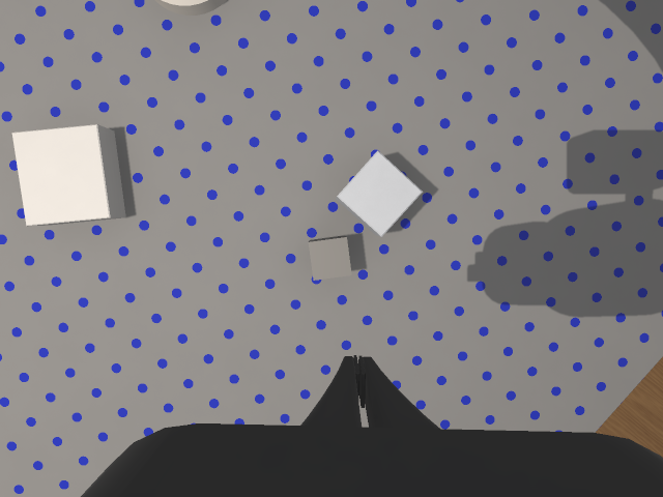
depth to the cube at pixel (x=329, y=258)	35.2 centimetres
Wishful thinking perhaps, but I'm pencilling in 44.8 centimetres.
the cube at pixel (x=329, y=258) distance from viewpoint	35.2 centimetres
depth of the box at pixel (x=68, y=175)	34.8 centimetres
